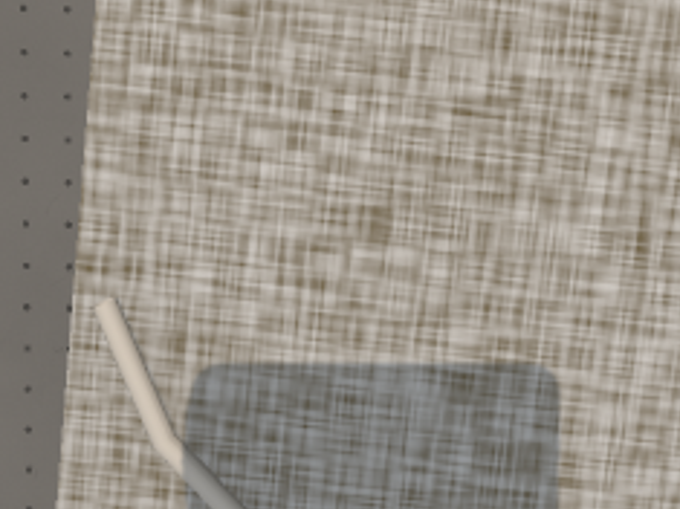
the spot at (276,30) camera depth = 24cm
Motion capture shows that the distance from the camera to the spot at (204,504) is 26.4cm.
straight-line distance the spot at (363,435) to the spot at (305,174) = 6.4cm
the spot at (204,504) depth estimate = 26.4cm
